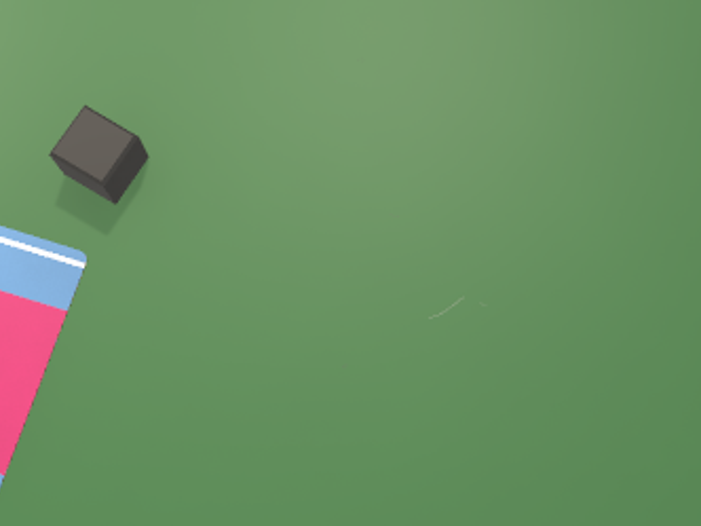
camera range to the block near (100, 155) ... 30 cm
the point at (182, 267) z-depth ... 31 cm
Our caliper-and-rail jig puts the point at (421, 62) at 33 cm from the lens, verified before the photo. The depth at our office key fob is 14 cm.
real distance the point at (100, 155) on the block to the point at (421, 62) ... 11 cm
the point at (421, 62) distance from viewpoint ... 33 cm
